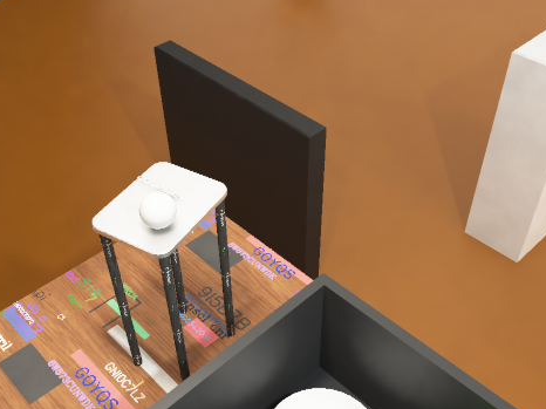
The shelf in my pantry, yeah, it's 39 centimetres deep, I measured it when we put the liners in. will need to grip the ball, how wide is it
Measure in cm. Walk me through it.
Distance ~ 69.2 cm
Edges: (140, 209), (176, 209)
Size in pixels = 176 - 140 = 36 px
Focal length ~ 660 px
True size = distance * size in pixels / focal length = 69.2 * 36 / 660 = 3.8 cm
